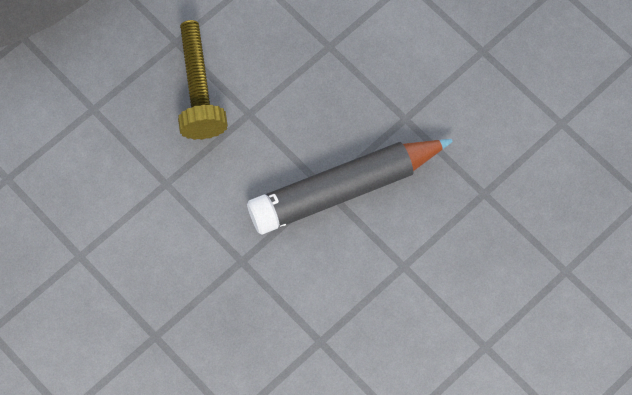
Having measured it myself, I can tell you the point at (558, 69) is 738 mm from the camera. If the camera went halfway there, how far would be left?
369 mm
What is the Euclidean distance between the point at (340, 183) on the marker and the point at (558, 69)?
121 mm
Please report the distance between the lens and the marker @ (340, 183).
699 mm
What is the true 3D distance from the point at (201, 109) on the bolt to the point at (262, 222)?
58 mm
